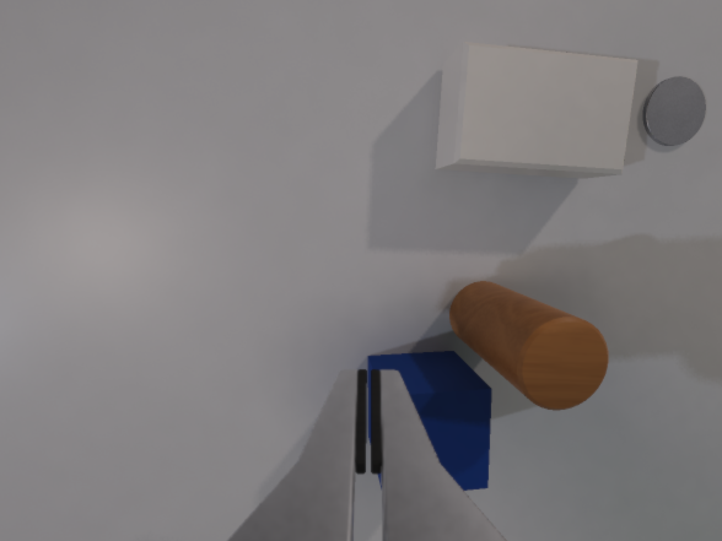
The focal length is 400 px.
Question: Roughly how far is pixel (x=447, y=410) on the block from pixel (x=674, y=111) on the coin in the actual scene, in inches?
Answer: About 5.7 inches.

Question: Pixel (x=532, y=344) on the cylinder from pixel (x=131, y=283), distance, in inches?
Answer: About 5.2 inches.

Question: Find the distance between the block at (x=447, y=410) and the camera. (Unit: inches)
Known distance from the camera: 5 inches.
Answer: 5 inches.

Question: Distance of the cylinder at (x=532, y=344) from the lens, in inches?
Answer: About 4.1 inches.

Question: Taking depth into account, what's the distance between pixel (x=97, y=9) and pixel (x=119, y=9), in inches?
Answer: About 0.3 inches.

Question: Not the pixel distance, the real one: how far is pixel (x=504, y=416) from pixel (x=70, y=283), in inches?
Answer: About 6.8 inches.

